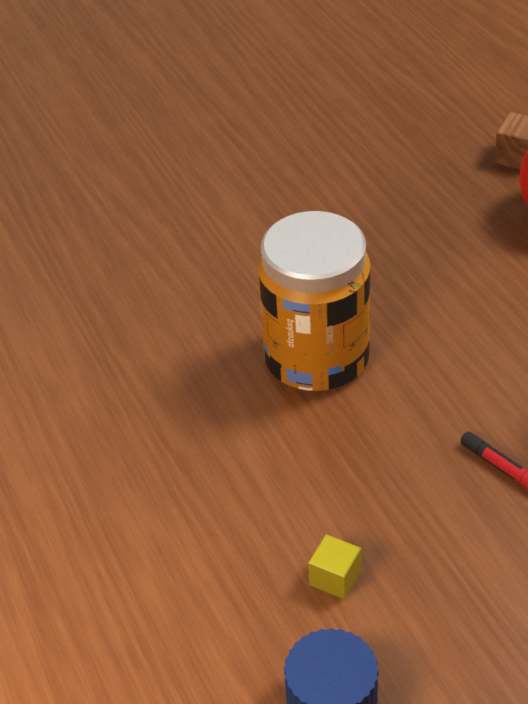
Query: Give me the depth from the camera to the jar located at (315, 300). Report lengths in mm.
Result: 812 mm
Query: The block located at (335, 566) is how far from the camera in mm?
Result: 746 mm
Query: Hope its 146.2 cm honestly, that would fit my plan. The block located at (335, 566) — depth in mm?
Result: 746 mm
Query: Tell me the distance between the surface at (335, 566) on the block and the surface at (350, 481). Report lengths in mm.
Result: 85 mm
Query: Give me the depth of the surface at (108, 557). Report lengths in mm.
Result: 787 mm
